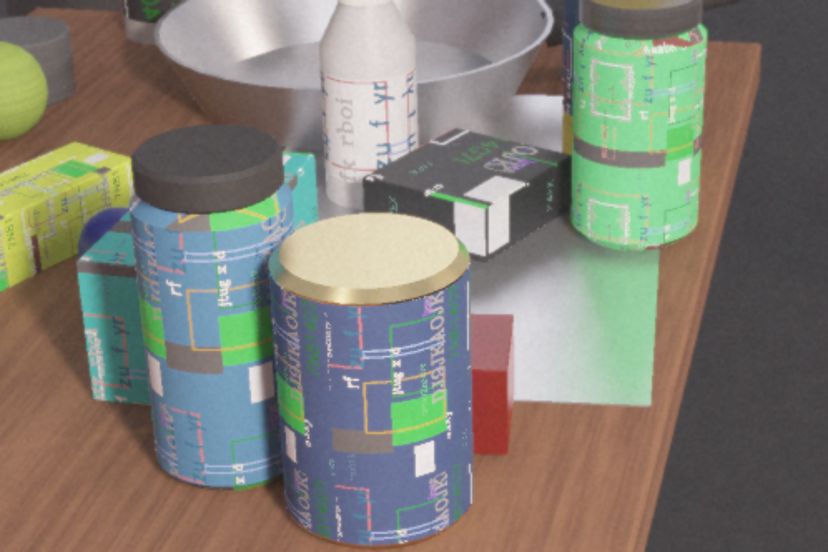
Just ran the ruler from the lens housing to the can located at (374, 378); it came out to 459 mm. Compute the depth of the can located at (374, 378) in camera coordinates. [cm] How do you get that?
Distance from the camera ≈ 45.9 cm (as stated)
Answer: 45.9 cm
